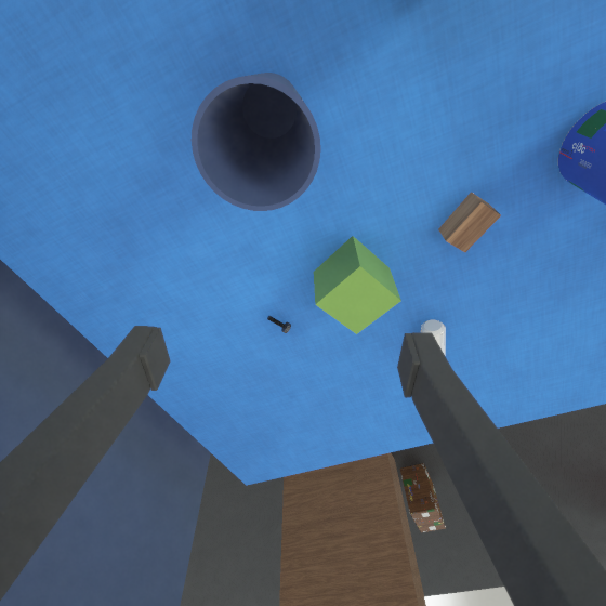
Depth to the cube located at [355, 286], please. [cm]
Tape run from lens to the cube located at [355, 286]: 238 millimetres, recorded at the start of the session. Depth: 23.8 cm.
